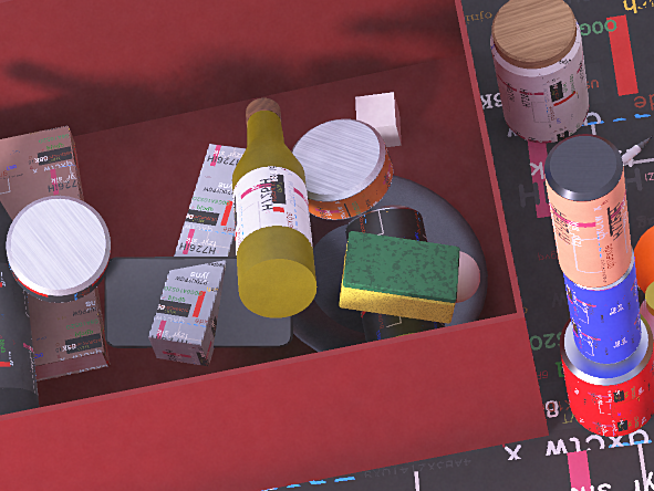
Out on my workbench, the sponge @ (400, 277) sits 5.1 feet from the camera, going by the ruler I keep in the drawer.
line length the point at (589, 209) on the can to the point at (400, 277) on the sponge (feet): 0.8
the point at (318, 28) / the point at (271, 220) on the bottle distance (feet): 1
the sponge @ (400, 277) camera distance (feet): 5.1
